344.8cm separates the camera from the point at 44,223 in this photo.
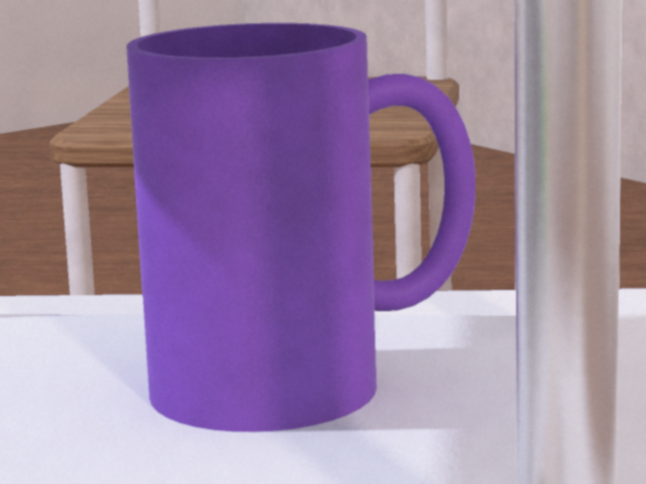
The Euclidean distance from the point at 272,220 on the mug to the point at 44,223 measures 300.4cm.
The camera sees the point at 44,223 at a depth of 344.8cm.
